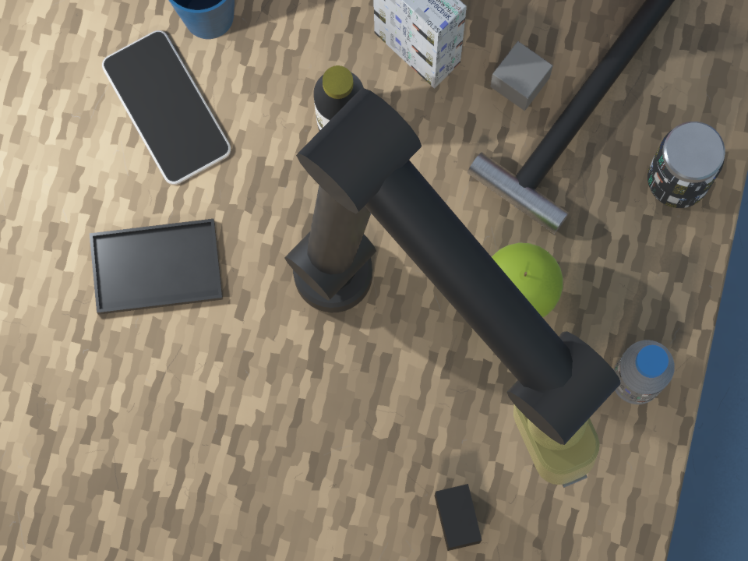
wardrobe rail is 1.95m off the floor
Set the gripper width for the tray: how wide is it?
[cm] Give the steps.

Distance ≈ 194.8 cm
Edges: (150, 225), (160, 306)
Size in the image = √((160 − 150)² + (306 − 225)²) = 82 px
Focal length ≈ 1890 px
Physical size = distance × size in the image / focal length = 194.8 × 82 / 1890 = 8.5 cm
